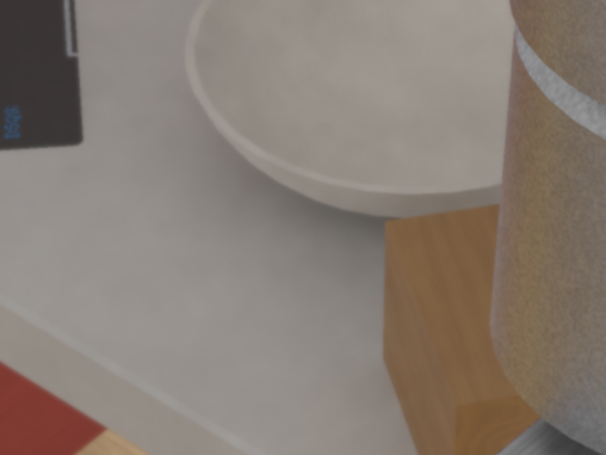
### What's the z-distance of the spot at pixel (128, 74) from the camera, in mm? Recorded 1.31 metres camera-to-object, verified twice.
1310 mm.

